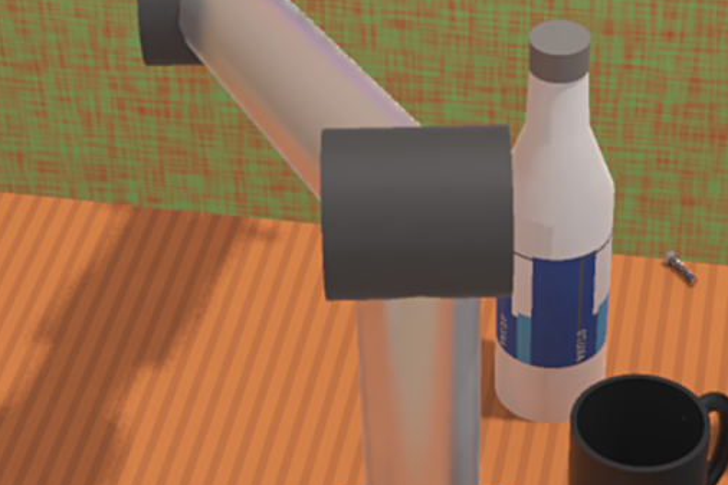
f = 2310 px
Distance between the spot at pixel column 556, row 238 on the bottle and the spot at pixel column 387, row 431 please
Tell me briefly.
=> Just about 33.2 centimetres.
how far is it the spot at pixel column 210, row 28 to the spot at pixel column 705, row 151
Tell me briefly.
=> It comes to 79.6 centimetres.
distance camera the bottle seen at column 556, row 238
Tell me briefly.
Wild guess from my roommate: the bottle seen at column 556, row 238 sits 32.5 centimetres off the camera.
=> 116.5 centimetres from the camera.
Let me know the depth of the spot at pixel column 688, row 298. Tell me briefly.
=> Roughly 132.2 centimetres.
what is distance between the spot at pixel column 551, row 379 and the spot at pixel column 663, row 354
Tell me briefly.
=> 9.1 centimetres or so.
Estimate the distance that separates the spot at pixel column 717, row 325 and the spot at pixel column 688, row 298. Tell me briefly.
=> That's roughly 2.8 centimetres.
